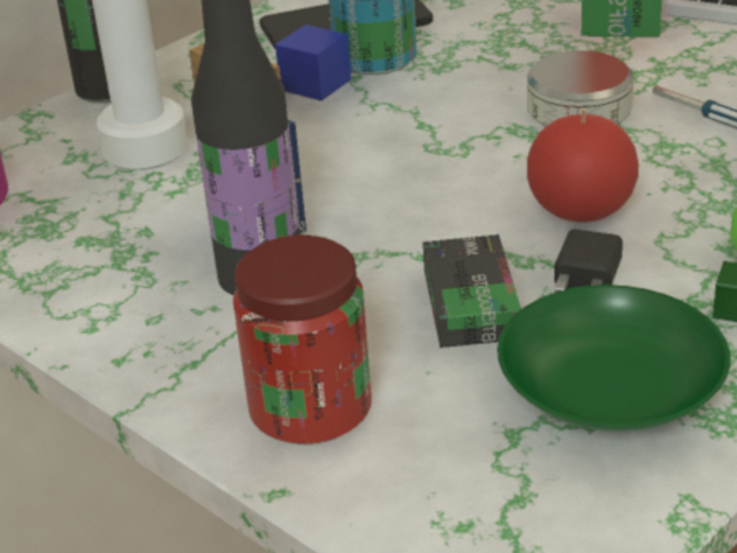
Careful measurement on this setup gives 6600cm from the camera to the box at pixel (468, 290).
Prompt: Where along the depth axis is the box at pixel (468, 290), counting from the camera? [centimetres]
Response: That 6600cm doesn't fit this picture. I'd estimate 89.7cm.

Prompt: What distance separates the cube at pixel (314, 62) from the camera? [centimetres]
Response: 115.9cm

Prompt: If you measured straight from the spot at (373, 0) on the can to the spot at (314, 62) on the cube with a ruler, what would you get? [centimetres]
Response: 7.3cm

